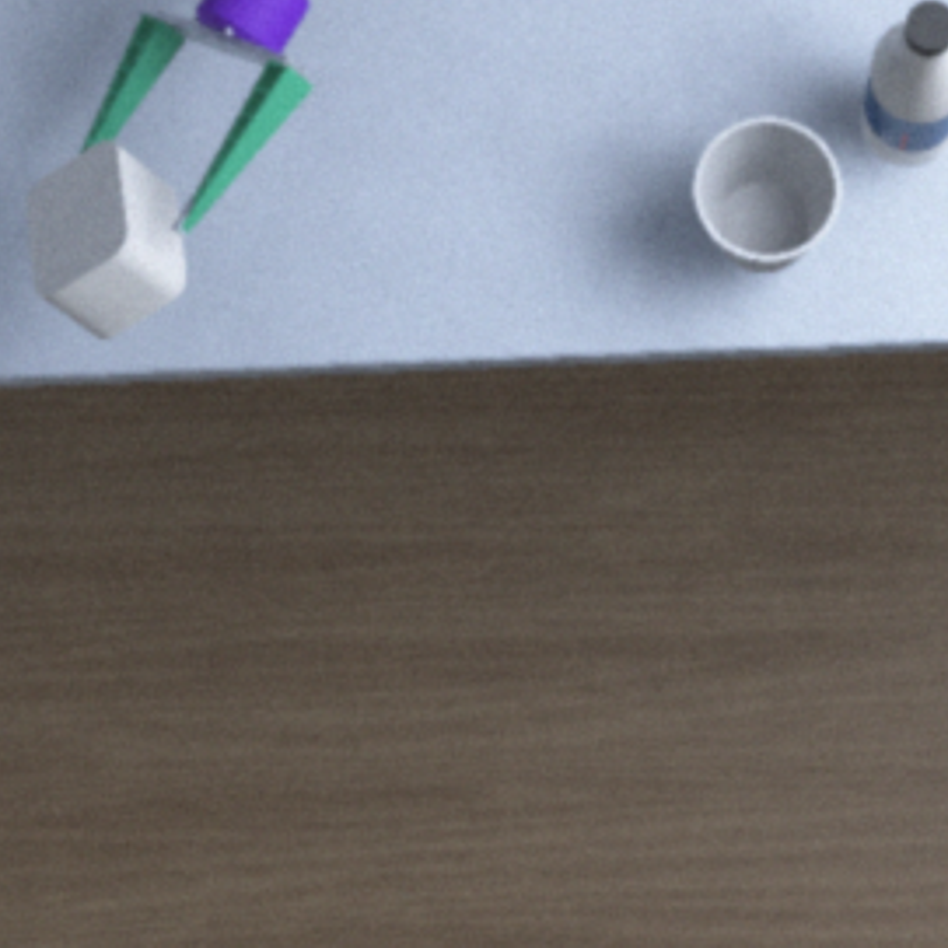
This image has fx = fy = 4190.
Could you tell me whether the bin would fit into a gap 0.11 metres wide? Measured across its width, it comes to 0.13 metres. No.
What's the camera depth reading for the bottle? Roughly 3.3 metres.
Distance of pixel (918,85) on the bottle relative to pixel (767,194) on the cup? Roughly 0.25 metres.
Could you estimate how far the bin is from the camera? Roughly 3.28 metres.
